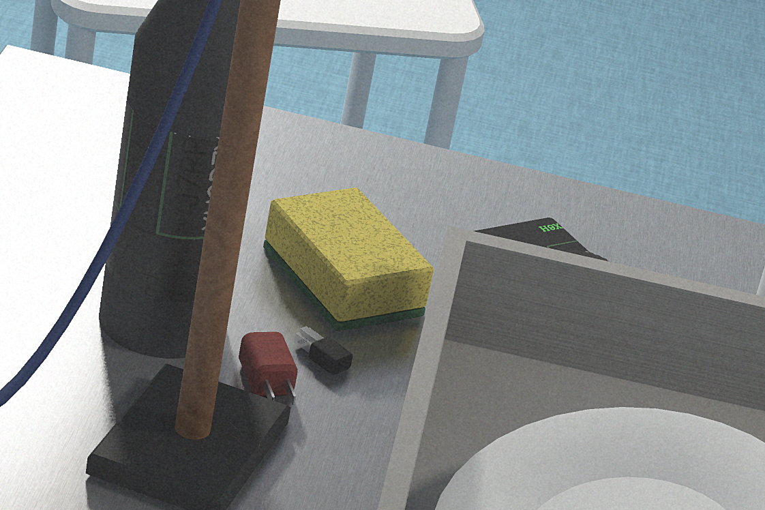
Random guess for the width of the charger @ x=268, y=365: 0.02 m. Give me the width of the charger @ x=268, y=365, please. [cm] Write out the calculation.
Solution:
Depth ≈ 138.8 cm
Edges: (246, 378), (293, 360)
Span in pixels = sqrt((293 - 246)^2 + (378 - 360)^2) = 50 px
Focal length ≈ 2410 px
Physical span = depth * span in pixels / focal length = 138.8 * 50 / 2410 = 2.9 cm
